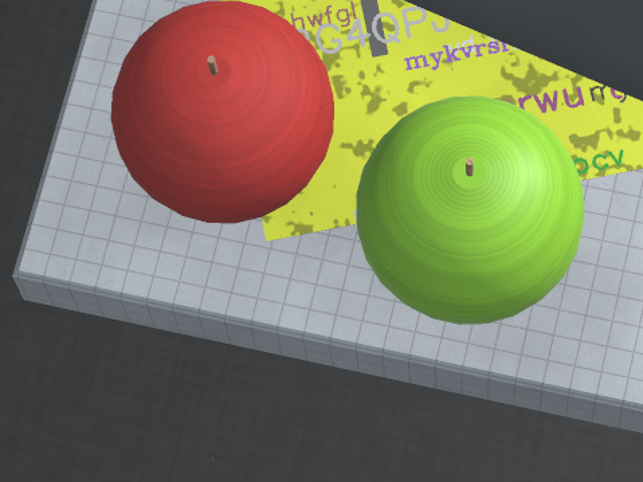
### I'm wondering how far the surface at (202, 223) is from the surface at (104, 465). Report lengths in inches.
roughly 33.1 inches

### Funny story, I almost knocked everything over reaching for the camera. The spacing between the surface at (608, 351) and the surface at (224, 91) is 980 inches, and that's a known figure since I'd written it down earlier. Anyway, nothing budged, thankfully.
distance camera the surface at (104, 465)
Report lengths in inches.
roughly 70.3 inches

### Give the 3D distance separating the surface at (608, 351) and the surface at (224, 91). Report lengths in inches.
Roughly 6.3 inches. The 980 inches figure must have the wrong number or unit.

